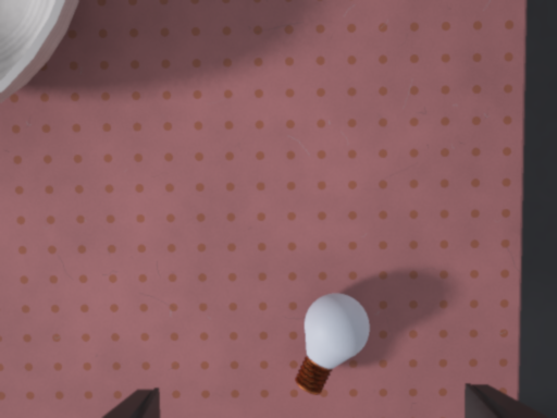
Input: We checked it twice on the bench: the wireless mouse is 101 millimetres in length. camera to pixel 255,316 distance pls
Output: 204 millimetres
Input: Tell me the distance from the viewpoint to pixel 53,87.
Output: 199 millimetres
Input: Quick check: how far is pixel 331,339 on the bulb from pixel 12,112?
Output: 184 millimetres
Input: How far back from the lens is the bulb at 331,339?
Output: 175 millimetres
